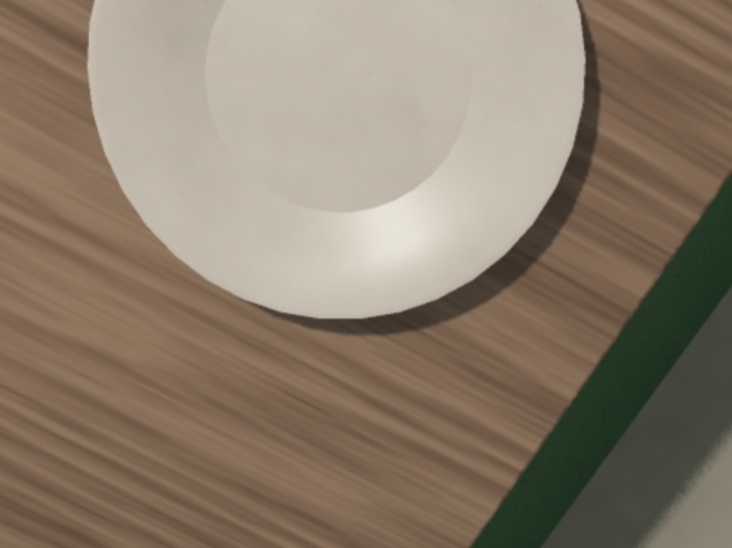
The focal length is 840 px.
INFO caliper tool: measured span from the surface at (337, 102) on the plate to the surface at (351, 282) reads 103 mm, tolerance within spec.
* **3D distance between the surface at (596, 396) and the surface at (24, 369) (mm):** 1108
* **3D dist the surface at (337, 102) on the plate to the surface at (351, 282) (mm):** 103
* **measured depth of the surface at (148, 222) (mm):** 475
